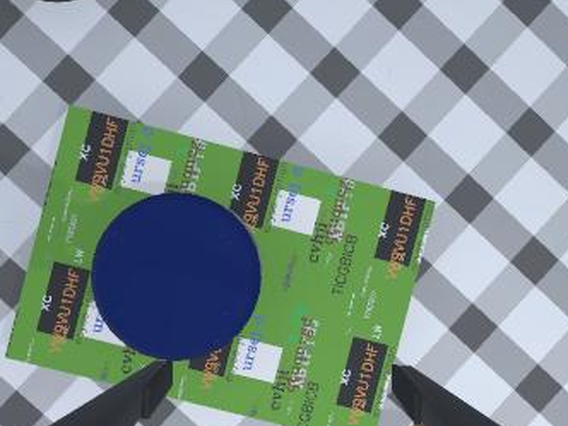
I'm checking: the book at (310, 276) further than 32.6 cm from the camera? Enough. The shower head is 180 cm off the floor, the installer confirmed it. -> Nope.
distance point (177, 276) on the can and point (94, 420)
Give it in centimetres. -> About 12 cm.
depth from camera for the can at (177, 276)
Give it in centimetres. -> About 20.8 cm.
